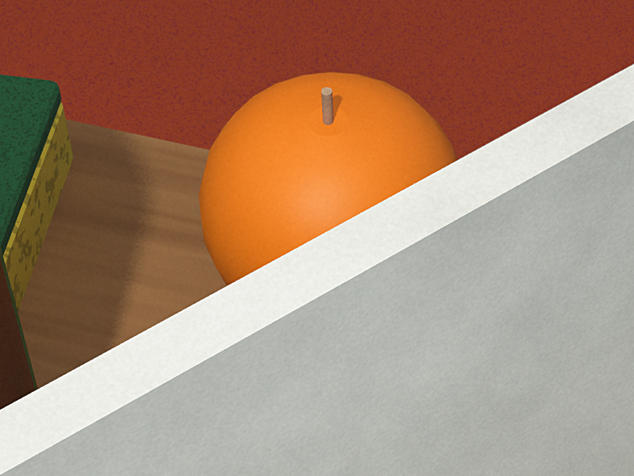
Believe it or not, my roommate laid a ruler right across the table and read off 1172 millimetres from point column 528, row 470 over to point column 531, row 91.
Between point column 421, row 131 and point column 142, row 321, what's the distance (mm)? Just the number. 90
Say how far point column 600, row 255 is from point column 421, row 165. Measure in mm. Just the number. 132
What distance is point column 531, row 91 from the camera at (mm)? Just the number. 1518
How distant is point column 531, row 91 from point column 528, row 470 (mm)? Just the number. 1172
